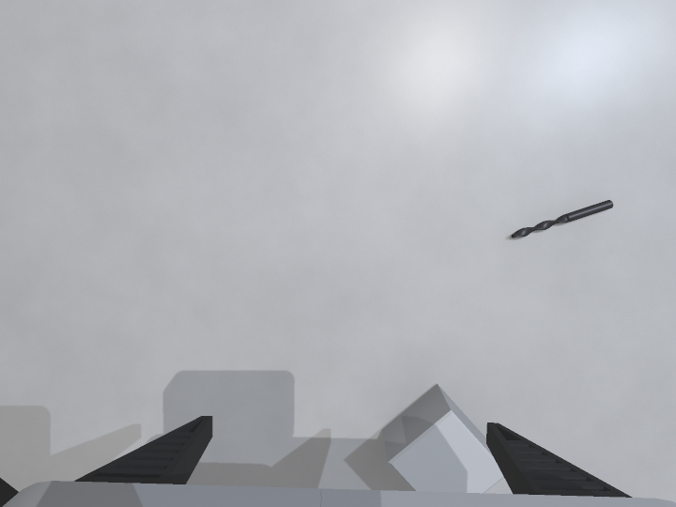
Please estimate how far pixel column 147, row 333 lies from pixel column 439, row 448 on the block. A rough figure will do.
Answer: Just about 7in.
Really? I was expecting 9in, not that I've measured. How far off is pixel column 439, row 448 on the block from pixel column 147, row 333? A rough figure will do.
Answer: About 7in, straight-line.
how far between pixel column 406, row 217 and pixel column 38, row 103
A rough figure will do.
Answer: About 9in, straight-line.
